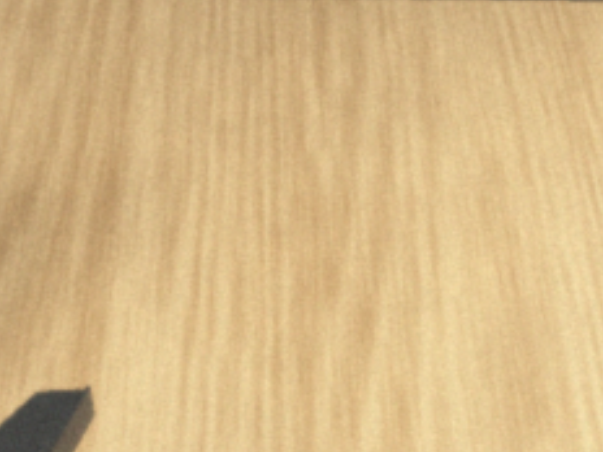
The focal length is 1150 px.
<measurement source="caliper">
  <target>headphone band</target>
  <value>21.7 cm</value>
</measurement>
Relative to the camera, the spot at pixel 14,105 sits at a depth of 59.9 cm.
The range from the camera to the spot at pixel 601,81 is 62 cm.
